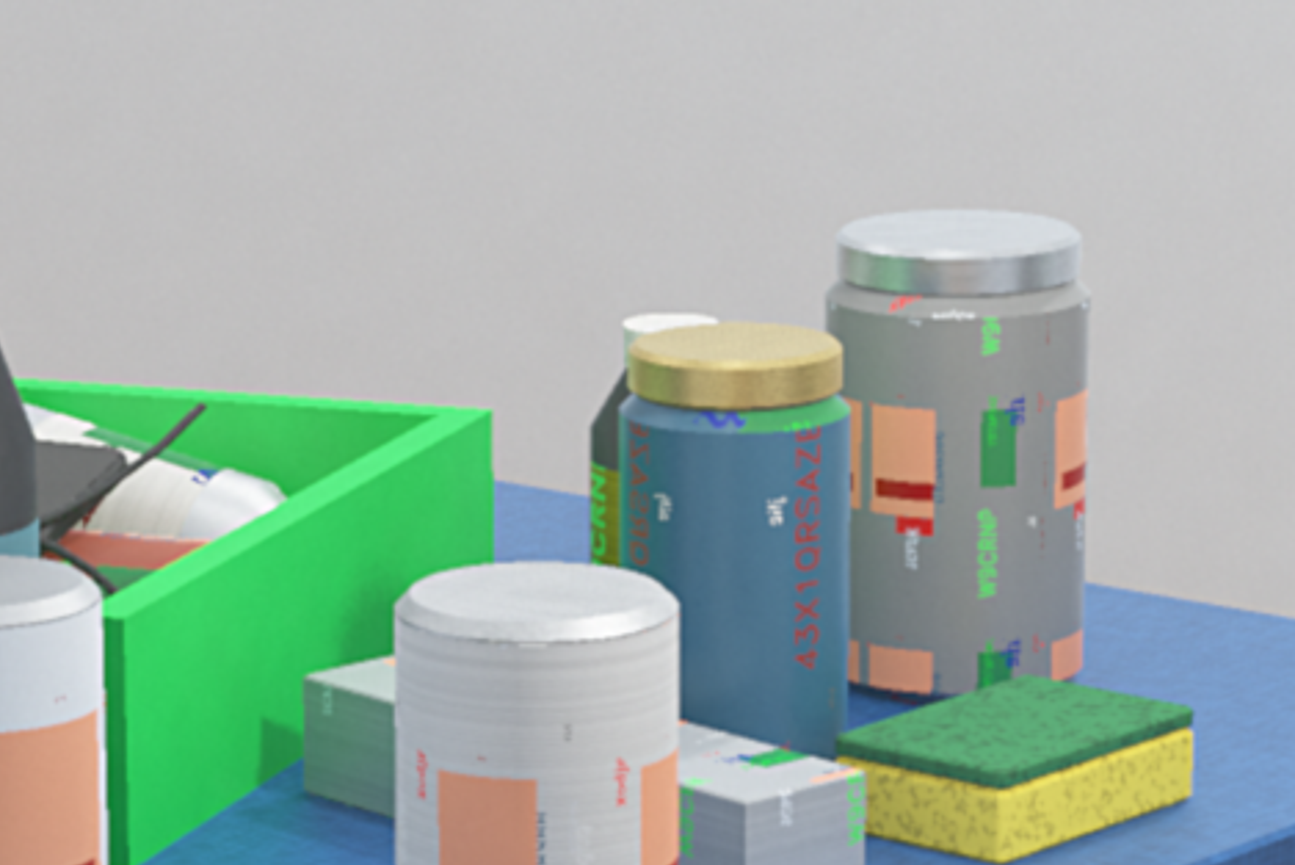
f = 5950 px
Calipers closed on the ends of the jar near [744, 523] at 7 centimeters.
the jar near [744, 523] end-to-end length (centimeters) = 7
